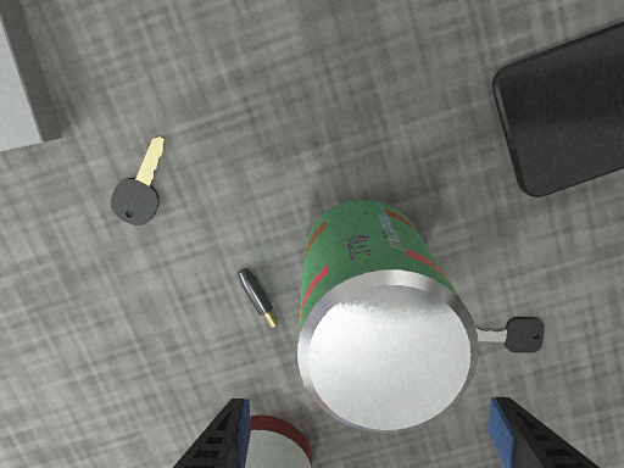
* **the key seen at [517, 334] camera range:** 13 in
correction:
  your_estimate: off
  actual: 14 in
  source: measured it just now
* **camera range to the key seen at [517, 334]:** 14 in
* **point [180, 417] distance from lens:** 15 in
